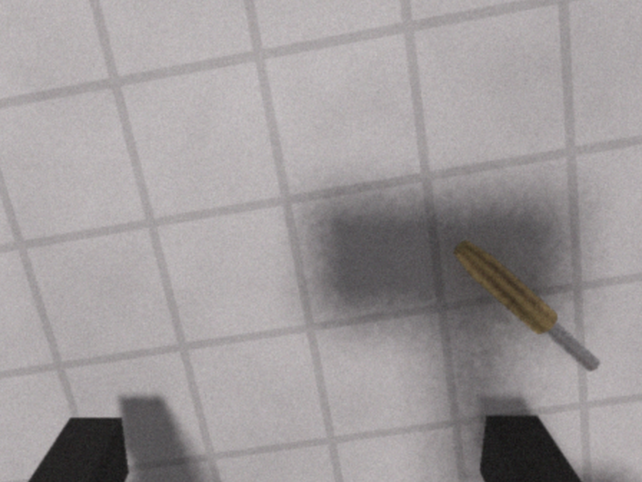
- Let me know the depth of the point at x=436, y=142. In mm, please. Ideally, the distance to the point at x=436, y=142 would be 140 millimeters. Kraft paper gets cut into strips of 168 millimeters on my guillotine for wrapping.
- 124 millimeters
